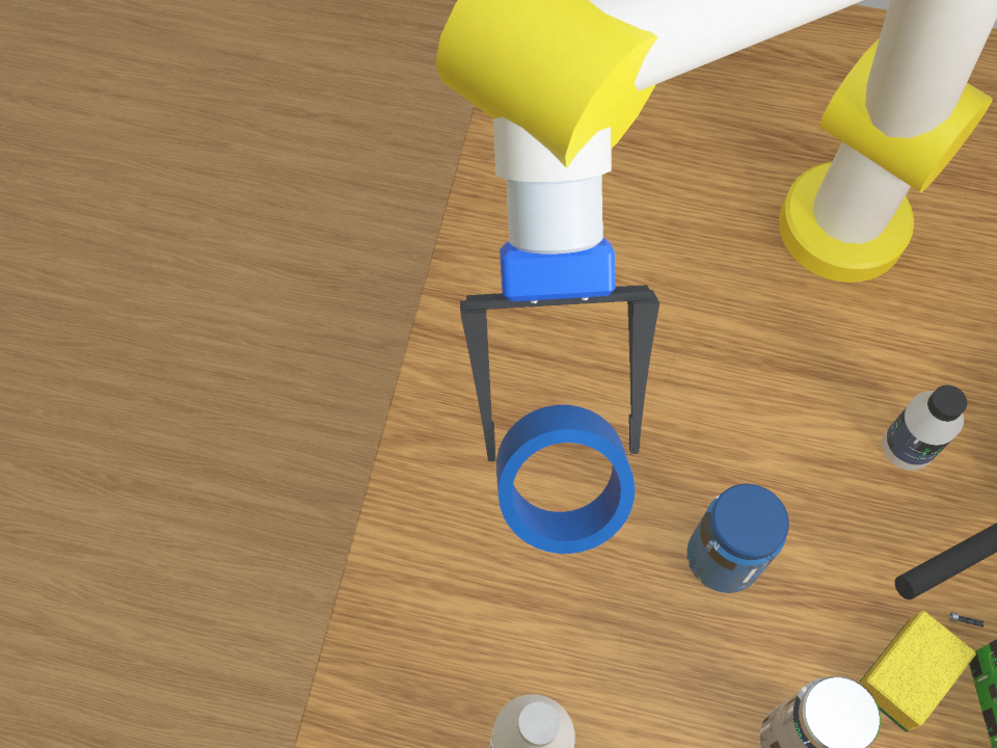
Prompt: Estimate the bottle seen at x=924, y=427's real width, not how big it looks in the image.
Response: Approx. 4.8 cm.

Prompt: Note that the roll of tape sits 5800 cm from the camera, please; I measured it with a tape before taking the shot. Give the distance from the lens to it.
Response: 5800 cm can't be right. It looks like about 89.3 cm.

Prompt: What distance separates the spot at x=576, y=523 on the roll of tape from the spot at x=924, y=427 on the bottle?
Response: Approx. 40.2 cm.

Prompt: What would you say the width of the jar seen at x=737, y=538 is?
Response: Approx. 6.9 cm.

